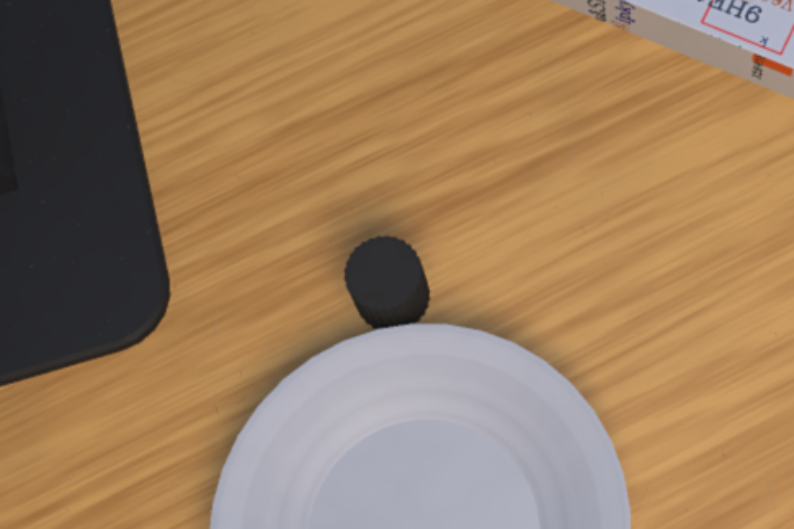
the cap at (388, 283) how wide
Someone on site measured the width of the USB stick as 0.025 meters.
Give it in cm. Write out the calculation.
Depth ~ 62.9 cm
Edges: (351, 294), (422, 271)
Span in the image = sqrt((422 - 351)**2 + (294 - 271)**2) = 75 px
Focal length ~ 1560 px
Actual span = depth * span in the image / focal length = 62.9 * 75 / 1560 = 3.0 cm
